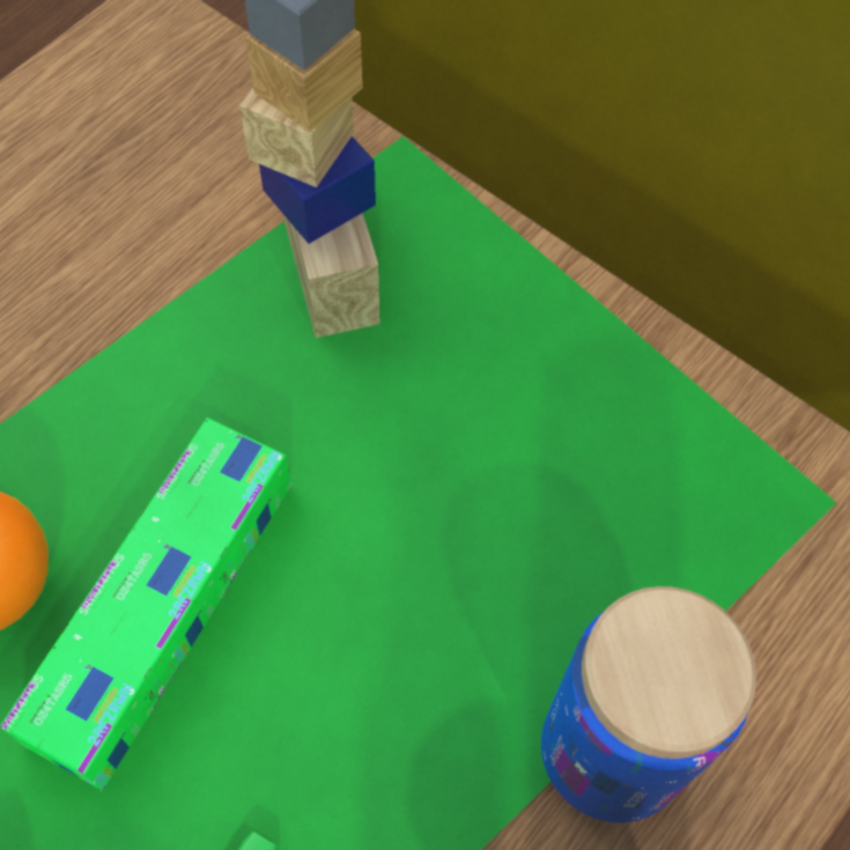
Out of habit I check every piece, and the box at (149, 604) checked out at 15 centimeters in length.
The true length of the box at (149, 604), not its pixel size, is 15 centimeters.
